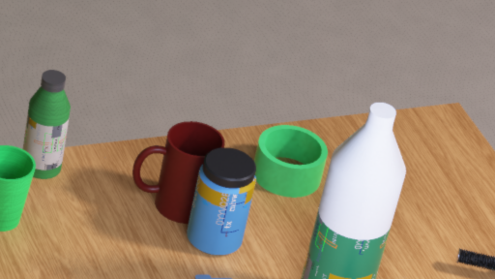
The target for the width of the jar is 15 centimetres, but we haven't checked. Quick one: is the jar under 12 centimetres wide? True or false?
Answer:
true
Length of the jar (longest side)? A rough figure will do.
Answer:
14 centimetres
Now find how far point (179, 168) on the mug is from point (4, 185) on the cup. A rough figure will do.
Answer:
22 centimetres
